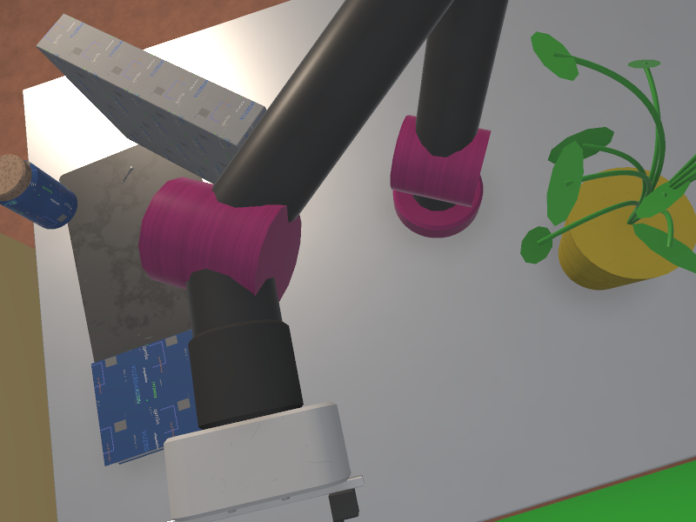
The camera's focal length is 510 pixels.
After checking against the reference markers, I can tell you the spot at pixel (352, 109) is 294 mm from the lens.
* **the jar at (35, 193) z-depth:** 519 mm
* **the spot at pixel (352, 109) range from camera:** 294 mm
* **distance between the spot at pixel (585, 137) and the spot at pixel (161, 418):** 423 mm
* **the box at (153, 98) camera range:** 426 mm
